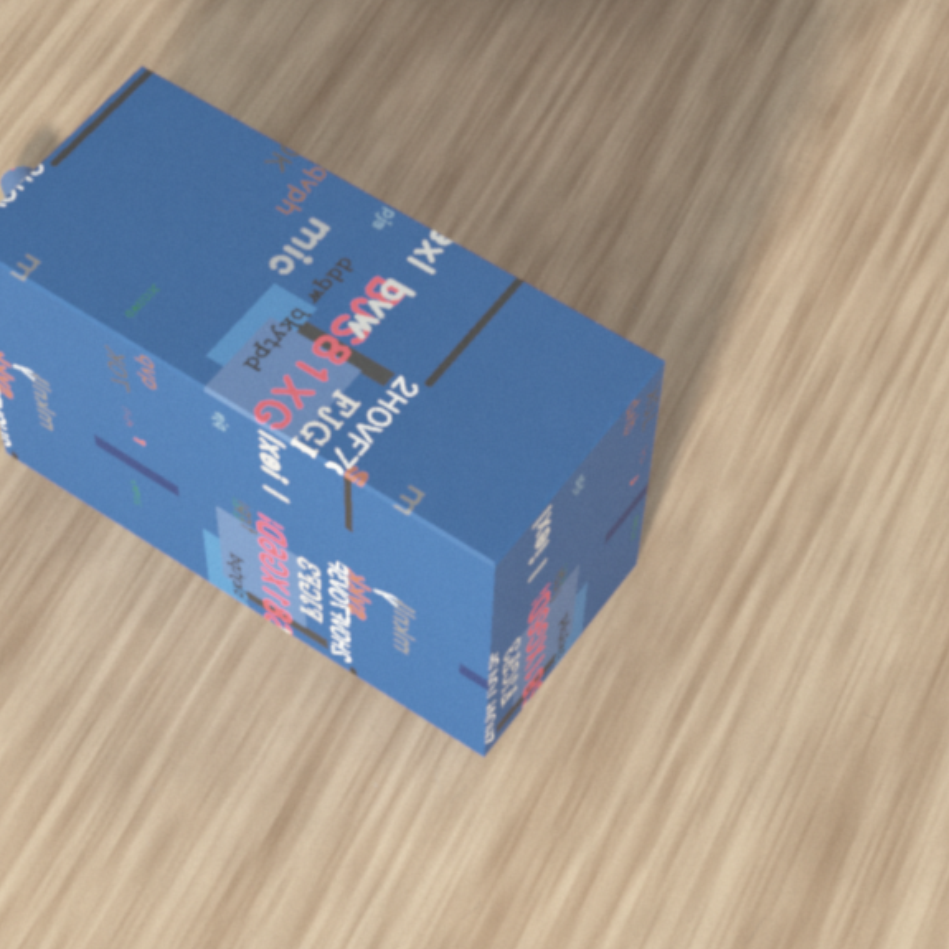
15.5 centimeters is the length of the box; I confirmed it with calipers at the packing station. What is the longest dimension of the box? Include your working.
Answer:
Real size ~ 15.5 cm (as stated)
So the length is 15.5 cm.
